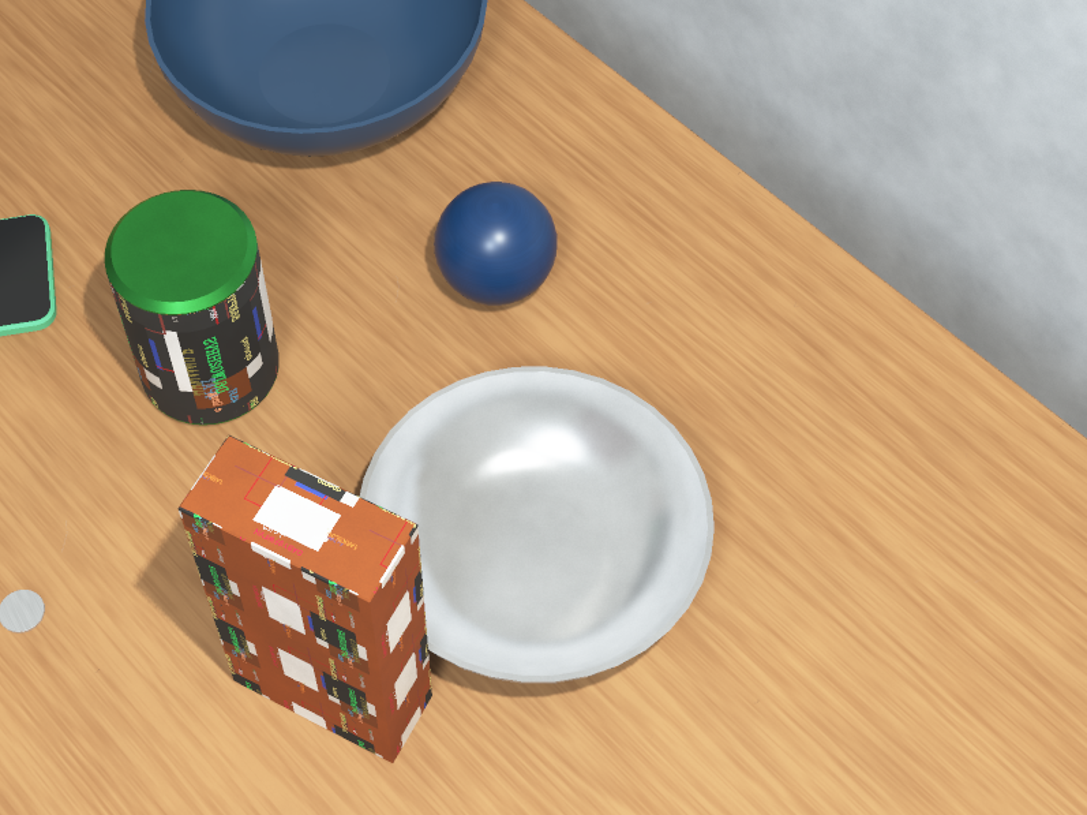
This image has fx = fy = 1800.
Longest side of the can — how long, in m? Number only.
0.124

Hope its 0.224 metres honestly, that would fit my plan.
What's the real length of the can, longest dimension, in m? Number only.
0.124

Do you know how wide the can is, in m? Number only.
0.07

